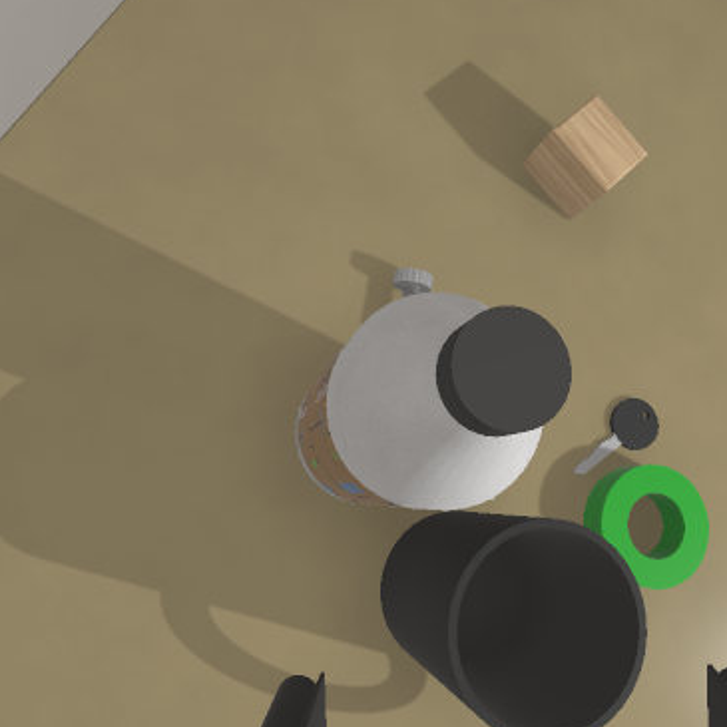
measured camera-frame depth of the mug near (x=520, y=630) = 33 centimetres
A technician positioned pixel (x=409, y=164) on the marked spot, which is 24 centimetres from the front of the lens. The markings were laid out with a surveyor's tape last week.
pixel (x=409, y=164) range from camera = 24 centimetres
